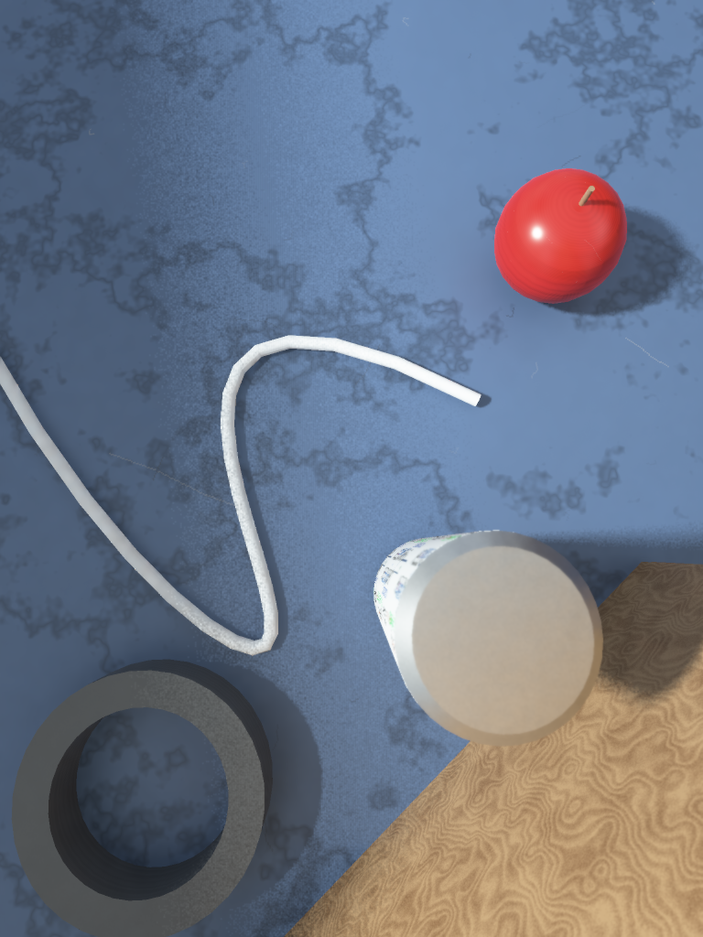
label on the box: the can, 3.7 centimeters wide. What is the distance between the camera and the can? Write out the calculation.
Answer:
Real size = 3.7 cm (your figure)
Edge pixels: (399, 669), (591, 594)
Size in the image = √((591 - 399)² + (669 - 594)²) = 206 px
Focal length ≈ 550 px
Depth = focal length · real size / size in the image = 550 · 3.7 / 206 = 9.9 cm
